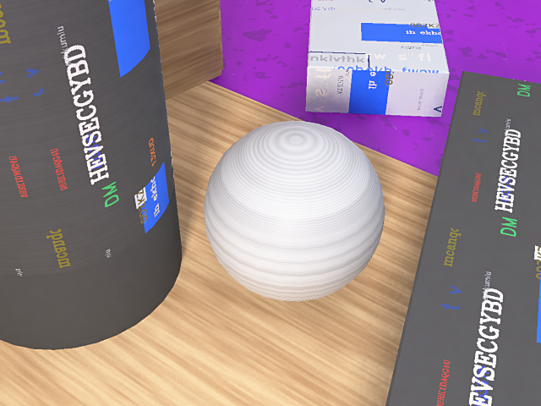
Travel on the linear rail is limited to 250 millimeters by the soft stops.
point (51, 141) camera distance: 205 millimeters
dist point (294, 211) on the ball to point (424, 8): 215 millimeters
